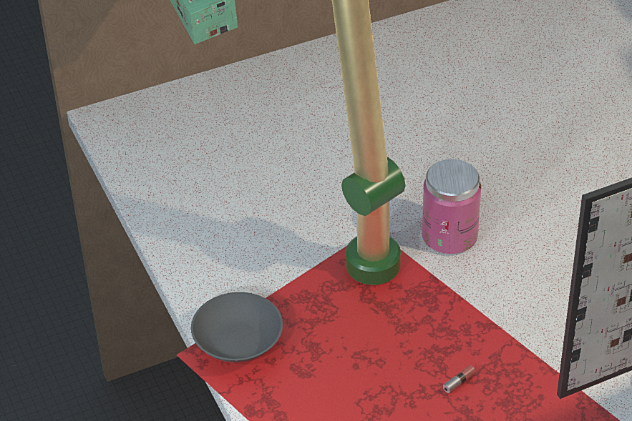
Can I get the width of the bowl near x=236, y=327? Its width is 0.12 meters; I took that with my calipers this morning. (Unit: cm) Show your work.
Physical span = 12.0 cm (given)
No estimate is needed, so the answer is 12.0 cm.
